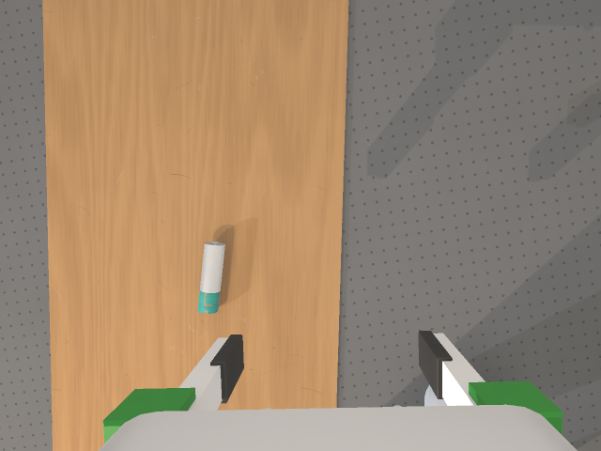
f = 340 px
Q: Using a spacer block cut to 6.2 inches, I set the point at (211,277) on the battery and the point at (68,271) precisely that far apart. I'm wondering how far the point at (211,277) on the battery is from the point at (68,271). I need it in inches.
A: 6.2 inches
